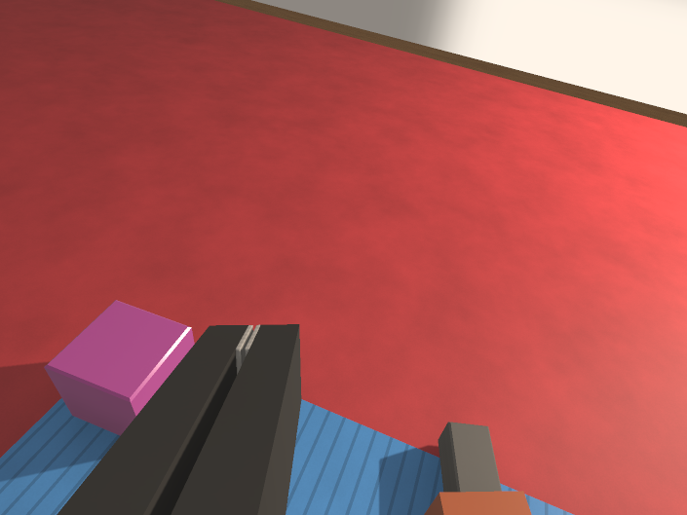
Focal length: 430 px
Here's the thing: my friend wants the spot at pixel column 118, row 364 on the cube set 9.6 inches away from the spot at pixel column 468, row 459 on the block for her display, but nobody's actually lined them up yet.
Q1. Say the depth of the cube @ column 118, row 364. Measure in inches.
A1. 8.2

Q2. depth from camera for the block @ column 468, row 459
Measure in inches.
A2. 8.6

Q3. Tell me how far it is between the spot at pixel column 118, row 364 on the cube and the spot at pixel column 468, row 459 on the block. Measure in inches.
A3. 7.2

